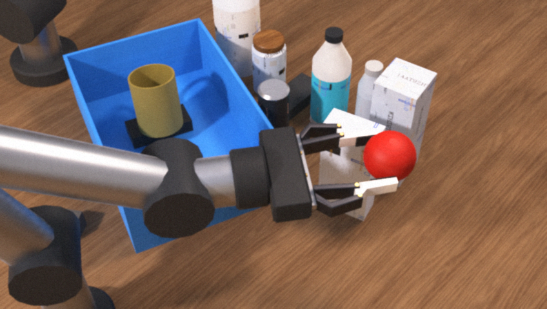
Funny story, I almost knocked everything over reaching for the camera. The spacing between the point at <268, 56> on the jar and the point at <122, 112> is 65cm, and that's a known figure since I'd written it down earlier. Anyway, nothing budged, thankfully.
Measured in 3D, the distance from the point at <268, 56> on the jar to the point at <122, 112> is 65cm.
